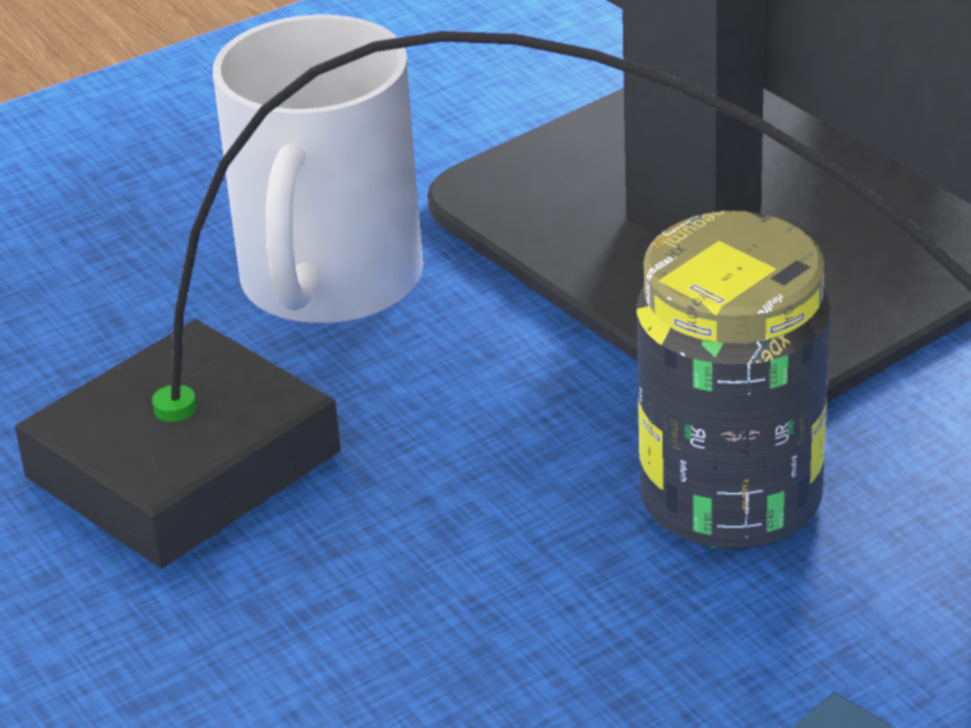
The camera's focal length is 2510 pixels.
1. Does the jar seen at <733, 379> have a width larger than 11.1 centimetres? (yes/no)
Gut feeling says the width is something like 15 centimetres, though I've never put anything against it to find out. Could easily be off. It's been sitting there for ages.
No
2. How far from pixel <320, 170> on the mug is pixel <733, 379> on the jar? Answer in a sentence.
The distance is about 21.1 centimetres.
